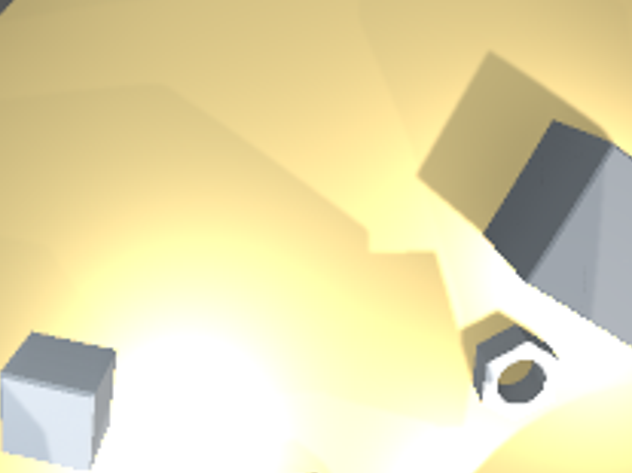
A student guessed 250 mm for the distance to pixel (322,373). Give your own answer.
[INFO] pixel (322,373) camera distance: 158 mm
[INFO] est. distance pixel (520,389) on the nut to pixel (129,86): 118 mm
